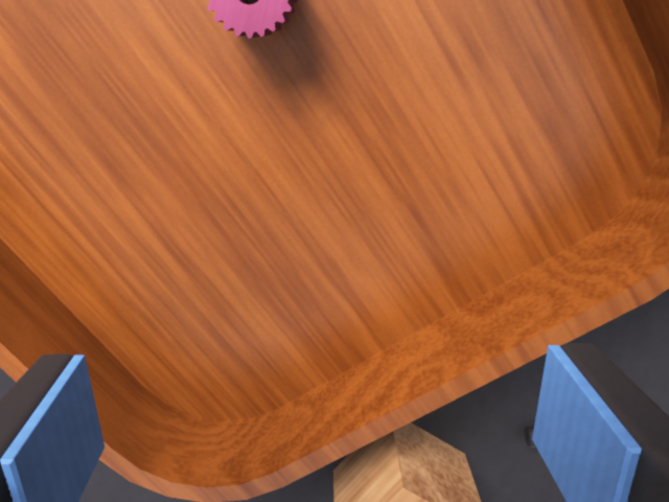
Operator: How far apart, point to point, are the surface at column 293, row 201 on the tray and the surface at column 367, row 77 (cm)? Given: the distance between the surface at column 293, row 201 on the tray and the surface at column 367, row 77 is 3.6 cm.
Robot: 3.6
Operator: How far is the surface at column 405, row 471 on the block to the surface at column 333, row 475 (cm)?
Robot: 3.8
